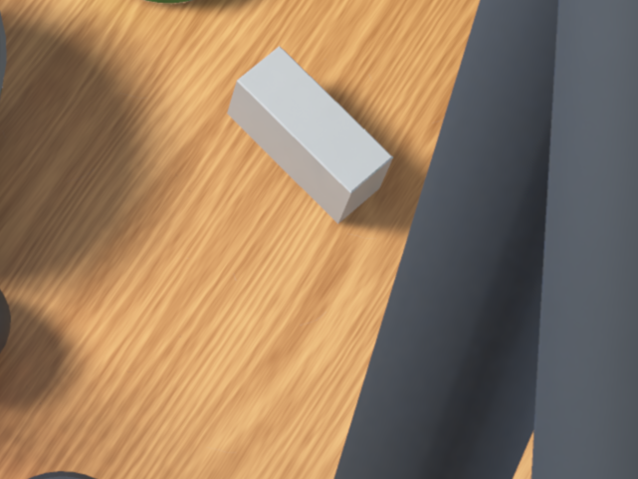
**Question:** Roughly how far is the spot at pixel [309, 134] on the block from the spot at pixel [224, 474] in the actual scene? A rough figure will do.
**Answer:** It comes to 0.19m.

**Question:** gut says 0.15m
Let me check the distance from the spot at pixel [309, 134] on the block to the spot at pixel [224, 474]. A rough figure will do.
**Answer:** Looks like 0.19m.

